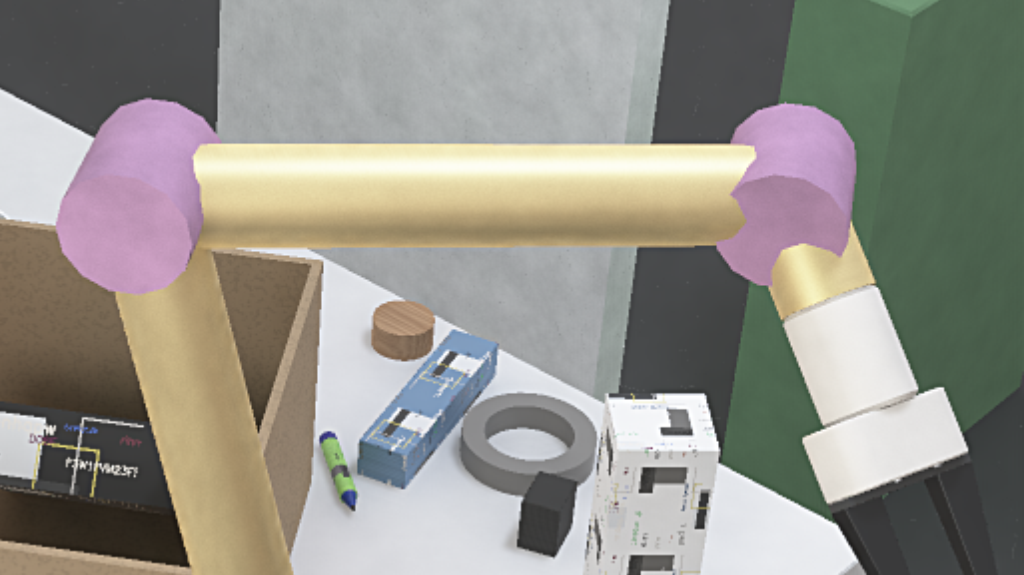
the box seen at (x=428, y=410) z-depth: 7.9 ft
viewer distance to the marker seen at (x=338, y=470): 7.8 ft
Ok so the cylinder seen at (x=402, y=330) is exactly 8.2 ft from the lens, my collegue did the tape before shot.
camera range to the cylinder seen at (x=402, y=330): 8.2 ft
